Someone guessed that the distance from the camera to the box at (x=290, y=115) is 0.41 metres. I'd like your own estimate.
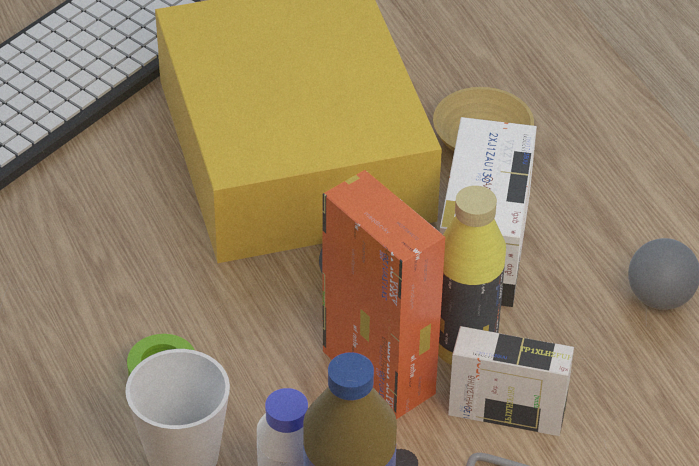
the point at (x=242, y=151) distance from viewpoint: 1.6 metres
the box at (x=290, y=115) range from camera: 1.63 metres
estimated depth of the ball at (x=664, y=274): 1.56 metres
